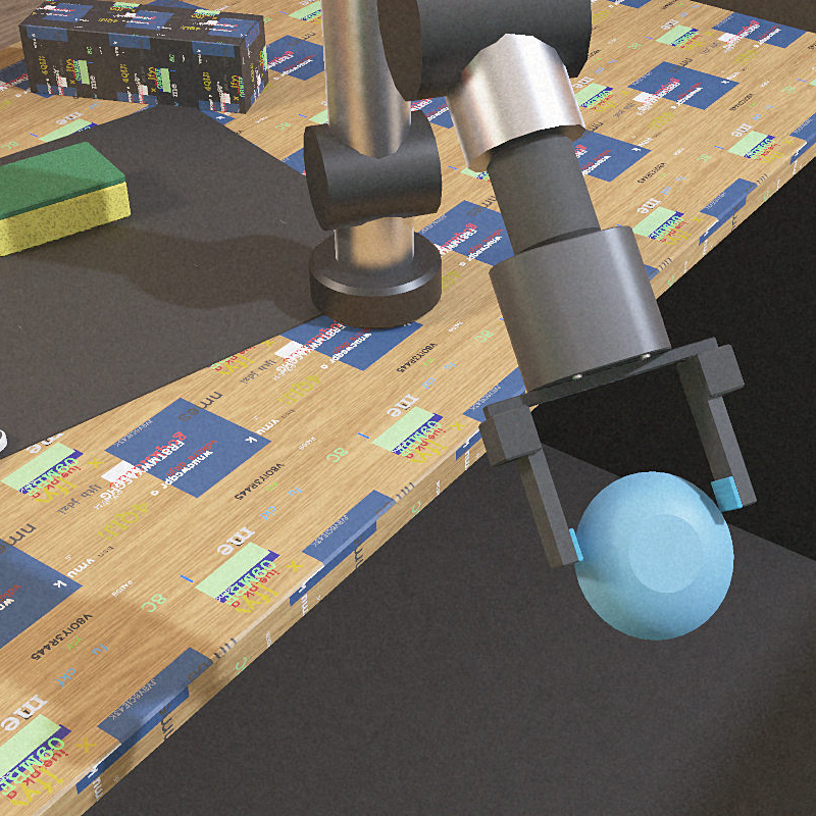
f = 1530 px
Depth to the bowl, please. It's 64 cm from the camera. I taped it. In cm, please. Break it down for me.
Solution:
Distance from the camera: about 64.0 cm (from the question)
So the depth is 64.0 cm.
